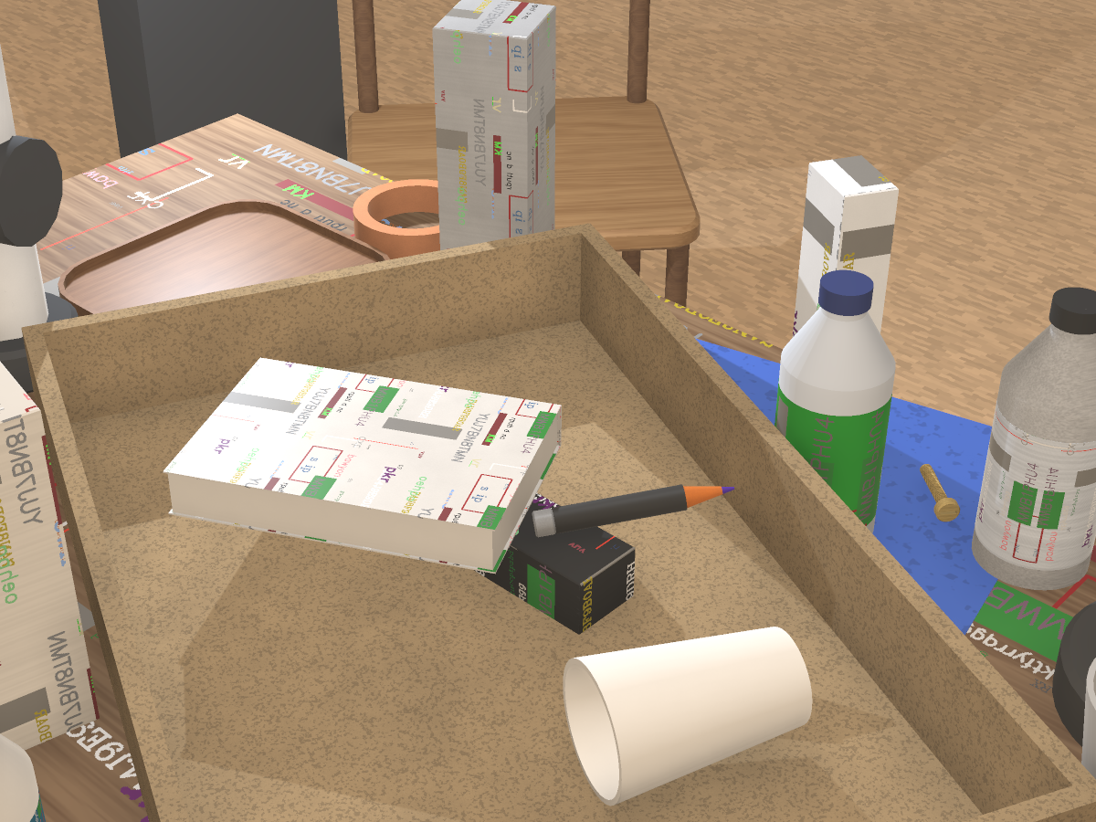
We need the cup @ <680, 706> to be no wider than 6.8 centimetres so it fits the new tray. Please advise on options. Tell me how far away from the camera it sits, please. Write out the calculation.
True size ≈ 6.3 cm
Edges: (663, 644), (713, 763)
Apparent size = √((713 − 663)² + (763 − 644)²) = 129 px
Focal length ≈ 1720 px
Depth = focal length × true size ÷ apparent size = 1720 × 6.3 ÷ 129 = 84.0 cm
